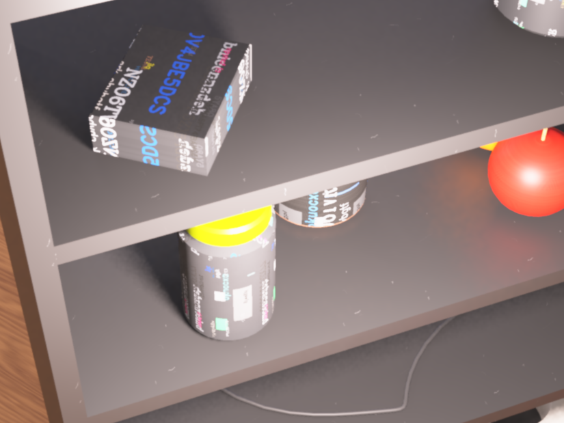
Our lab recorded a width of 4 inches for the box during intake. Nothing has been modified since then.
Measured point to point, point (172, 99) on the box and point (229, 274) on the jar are 7 inches apart.
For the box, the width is 4 inches.
